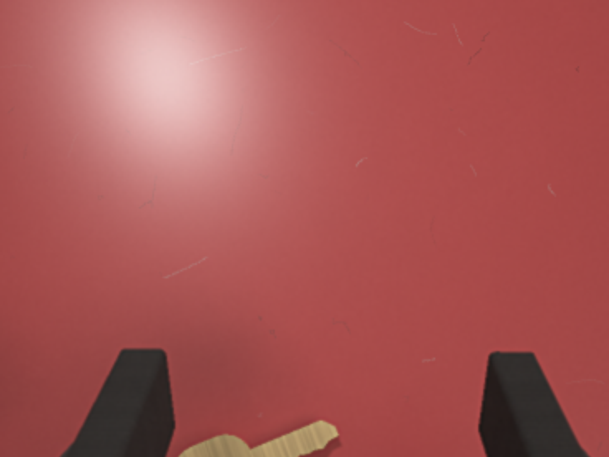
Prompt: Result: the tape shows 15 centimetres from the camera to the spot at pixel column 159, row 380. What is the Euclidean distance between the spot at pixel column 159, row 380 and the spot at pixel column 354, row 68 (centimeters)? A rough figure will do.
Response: 17 centimetres

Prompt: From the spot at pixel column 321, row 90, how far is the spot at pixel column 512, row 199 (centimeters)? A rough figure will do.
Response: 9 centimetres

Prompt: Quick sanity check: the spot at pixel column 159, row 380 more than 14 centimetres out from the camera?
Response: yep

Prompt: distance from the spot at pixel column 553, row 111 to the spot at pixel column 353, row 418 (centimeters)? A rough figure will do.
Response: 15 centimetres

